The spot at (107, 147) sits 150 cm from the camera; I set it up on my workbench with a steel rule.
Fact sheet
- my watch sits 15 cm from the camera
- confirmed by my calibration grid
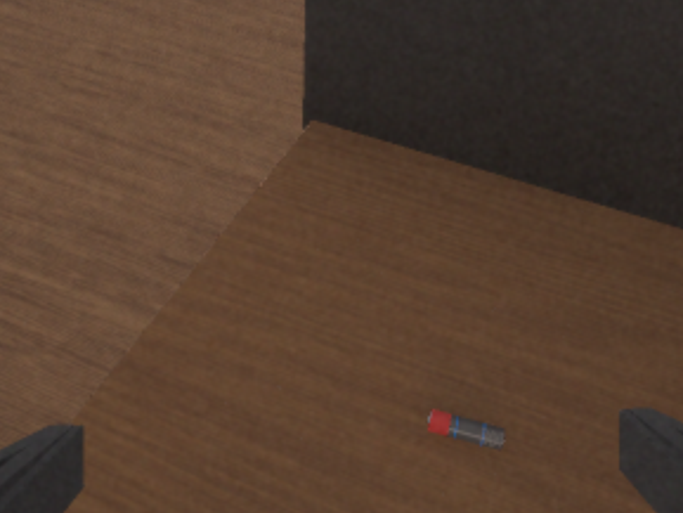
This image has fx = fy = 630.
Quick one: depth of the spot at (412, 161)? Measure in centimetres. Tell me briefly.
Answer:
57.1 cm from the camera.
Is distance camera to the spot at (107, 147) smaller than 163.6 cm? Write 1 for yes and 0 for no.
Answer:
1
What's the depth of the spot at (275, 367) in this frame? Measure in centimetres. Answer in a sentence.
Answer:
The camera is 42.5 cm from the spot at (275, 367).
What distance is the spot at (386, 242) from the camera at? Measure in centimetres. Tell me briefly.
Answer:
Depth: 50.3 cm.
